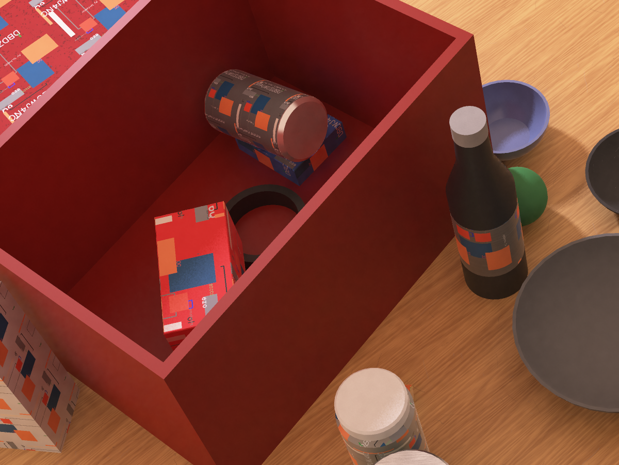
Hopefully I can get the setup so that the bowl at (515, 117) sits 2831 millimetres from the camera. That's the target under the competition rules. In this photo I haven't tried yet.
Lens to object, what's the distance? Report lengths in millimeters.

1417 mm

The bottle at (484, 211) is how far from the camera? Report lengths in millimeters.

1195 mm

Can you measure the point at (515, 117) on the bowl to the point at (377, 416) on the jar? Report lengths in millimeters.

434 mm

